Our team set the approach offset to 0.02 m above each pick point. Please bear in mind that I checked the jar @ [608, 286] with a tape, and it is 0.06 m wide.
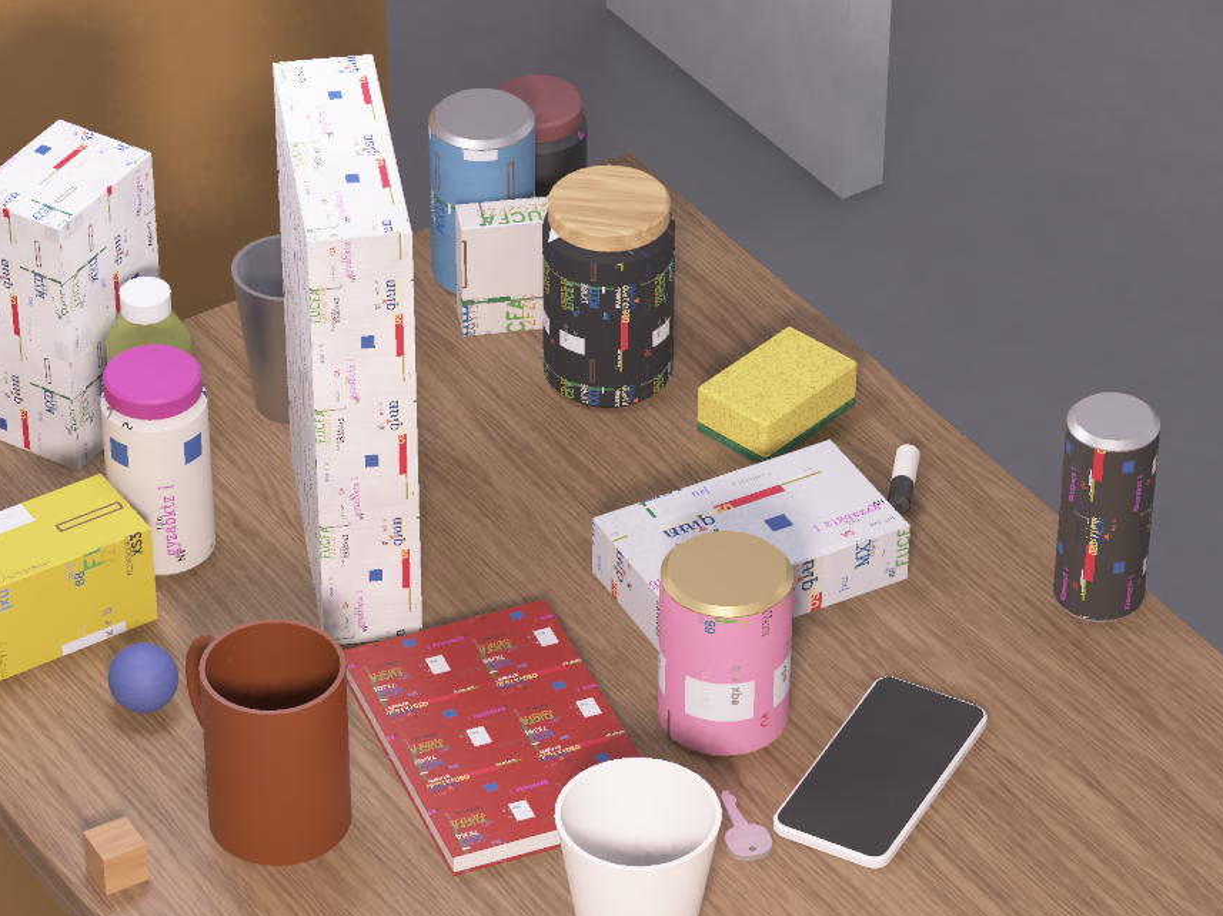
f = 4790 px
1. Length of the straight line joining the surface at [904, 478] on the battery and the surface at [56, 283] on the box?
0.39 m.
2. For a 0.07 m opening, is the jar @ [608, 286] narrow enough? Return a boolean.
True
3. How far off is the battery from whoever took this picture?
2.16 m.
